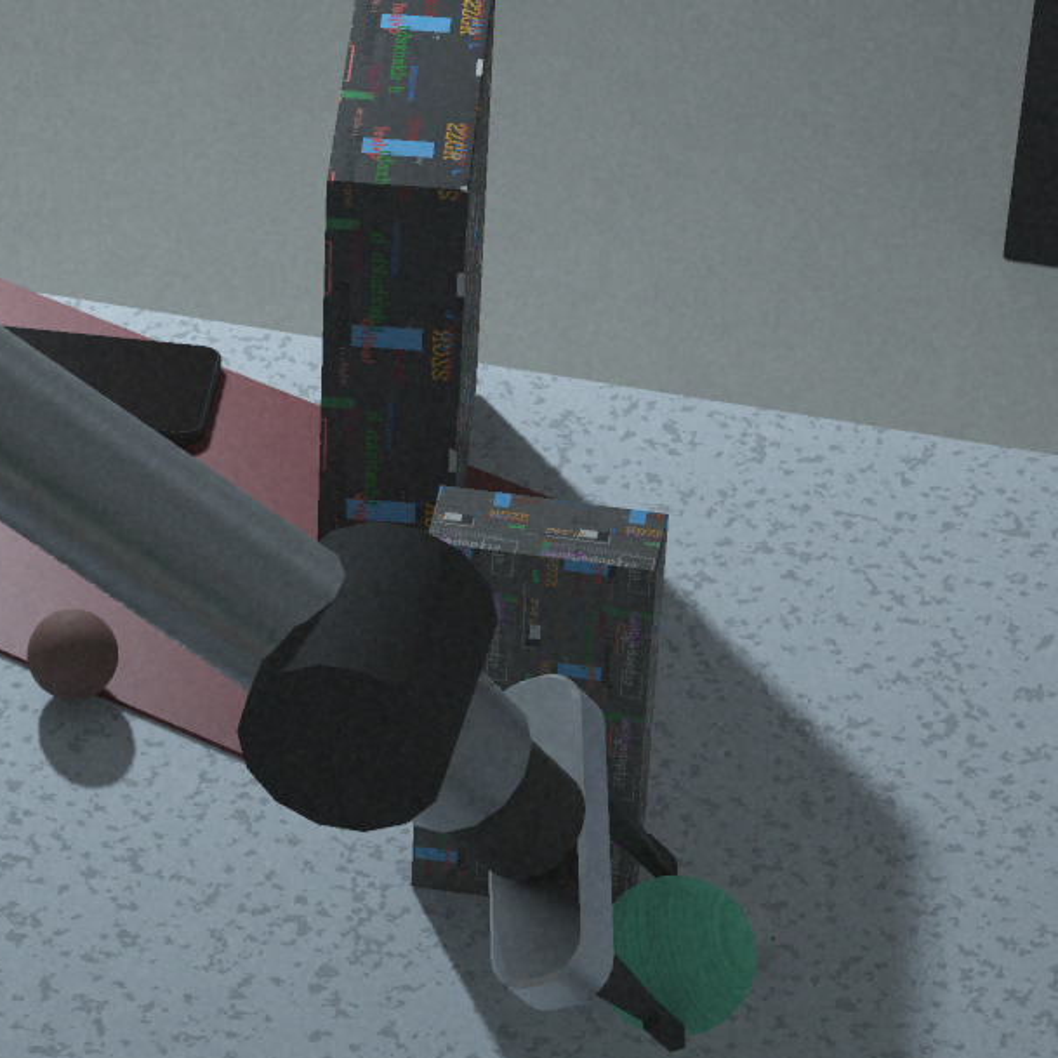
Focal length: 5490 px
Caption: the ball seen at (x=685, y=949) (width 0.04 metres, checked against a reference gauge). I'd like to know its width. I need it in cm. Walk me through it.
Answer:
True span = 4.0 cm, as given
Answer: 4.0 cm
